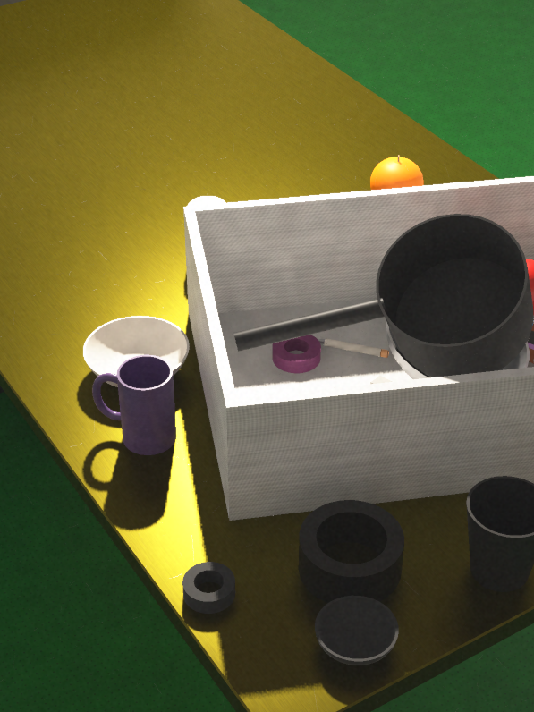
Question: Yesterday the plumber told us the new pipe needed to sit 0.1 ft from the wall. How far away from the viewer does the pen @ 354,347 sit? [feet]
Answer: Roughly 5.7 ft.

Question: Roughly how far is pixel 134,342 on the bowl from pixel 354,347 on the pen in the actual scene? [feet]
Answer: Roughly 0.9 ft.

